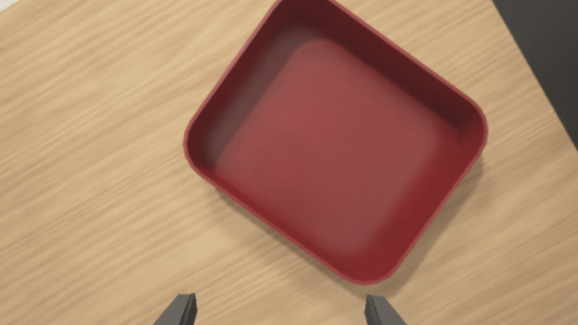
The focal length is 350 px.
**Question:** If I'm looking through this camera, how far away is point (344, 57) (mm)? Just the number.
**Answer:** 394

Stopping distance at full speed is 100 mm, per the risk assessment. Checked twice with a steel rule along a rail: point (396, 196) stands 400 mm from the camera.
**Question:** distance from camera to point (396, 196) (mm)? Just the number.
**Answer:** 400

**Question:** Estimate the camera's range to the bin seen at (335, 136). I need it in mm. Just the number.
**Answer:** 398

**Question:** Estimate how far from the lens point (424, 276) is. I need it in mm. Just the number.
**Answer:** 405

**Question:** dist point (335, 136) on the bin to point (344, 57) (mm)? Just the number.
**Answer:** 89

